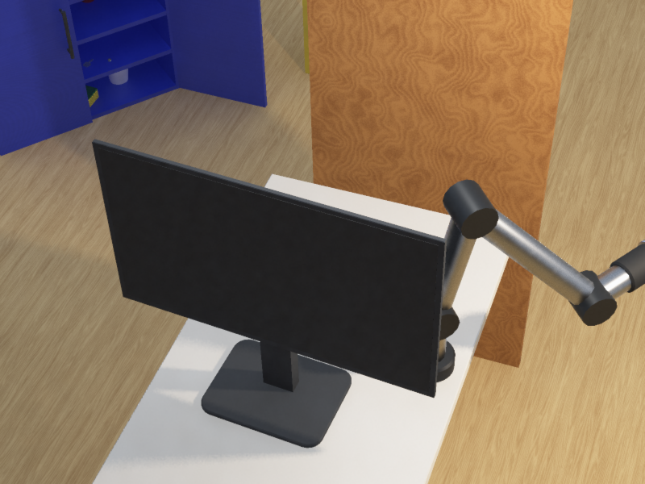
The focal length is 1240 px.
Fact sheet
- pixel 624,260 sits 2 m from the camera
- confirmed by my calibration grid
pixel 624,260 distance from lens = 2 m.
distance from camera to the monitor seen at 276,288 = 1.8 m.
